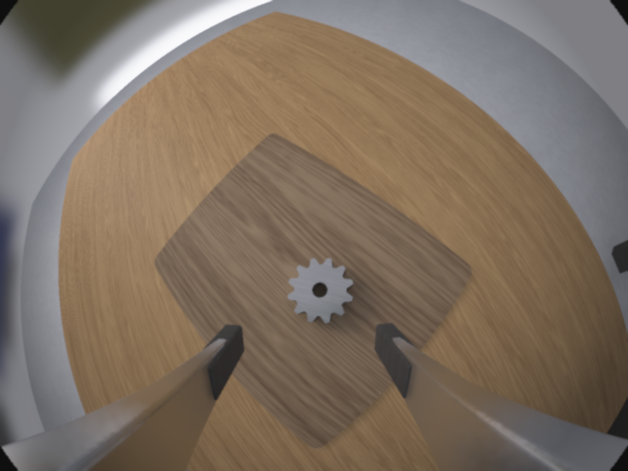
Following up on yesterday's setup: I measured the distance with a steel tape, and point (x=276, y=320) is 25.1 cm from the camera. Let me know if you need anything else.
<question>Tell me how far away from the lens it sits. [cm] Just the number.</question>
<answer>25.1</answer>
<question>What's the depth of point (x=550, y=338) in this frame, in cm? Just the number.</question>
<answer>17.6</answer>
